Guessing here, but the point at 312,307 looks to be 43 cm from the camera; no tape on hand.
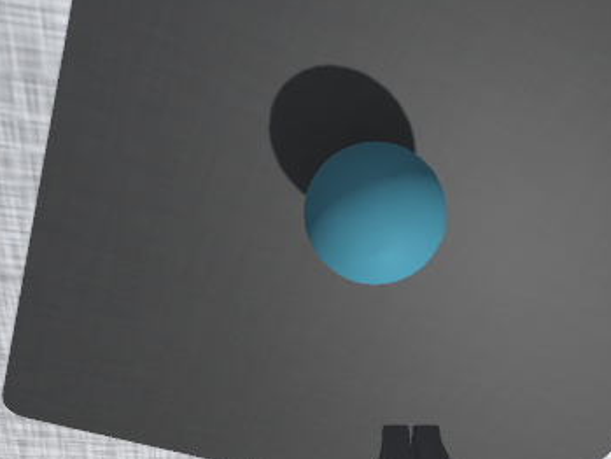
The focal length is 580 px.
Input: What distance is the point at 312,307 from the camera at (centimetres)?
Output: 34.5 cm.
